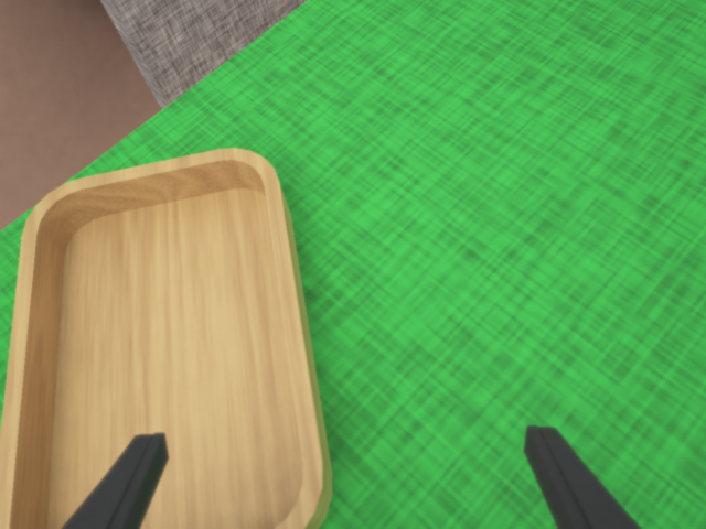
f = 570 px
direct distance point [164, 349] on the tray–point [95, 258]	4.7 centimeters
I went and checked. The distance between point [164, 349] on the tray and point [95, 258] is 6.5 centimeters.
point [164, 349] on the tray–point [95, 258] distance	6.5 centimeters
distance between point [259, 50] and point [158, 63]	146 centimeters
